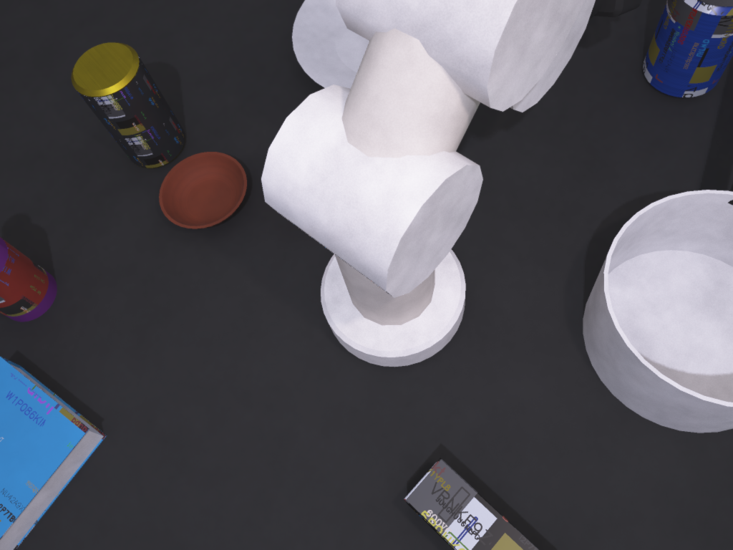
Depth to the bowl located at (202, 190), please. approximately 65.5 cm
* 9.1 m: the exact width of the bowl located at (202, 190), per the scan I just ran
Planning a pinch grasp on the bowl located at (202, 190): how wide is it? It looks closer to 9.1 cm, so I'd double-check that 9.1 m.
